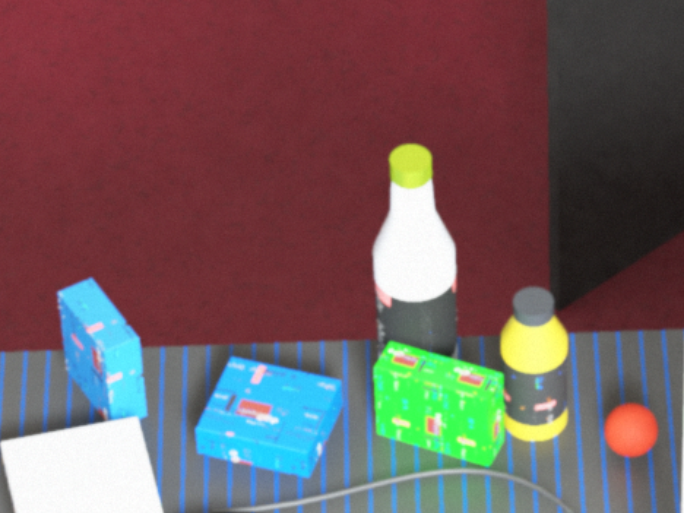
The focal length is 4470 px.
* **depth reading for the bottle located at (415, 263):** 10.8 ft
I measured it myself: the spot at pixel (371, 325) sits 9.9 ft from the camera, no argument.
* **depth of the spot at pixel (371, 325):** 9.9 ft
